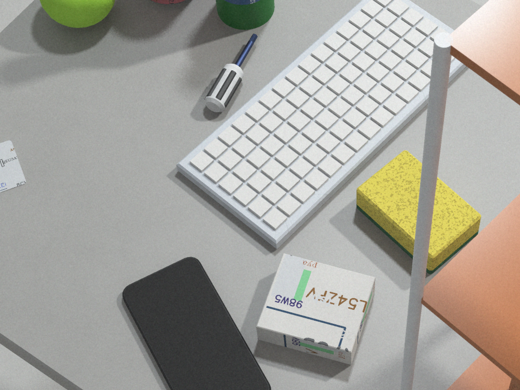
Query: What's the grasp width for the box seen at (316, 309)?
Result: roughly 8.9 centimetres
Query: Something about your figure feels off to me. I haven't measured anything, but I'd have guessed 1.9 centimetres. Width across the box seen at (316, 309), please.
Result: roughly 8.9 centimetres
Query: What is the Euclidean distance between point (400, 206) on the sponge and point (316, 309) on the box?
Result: roughly 12.6 centimetres
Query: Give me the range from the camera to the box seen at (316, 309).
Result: roughly 109.7 centimetres
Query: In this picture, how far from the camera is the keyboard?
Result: roughly 121.3 centimetres
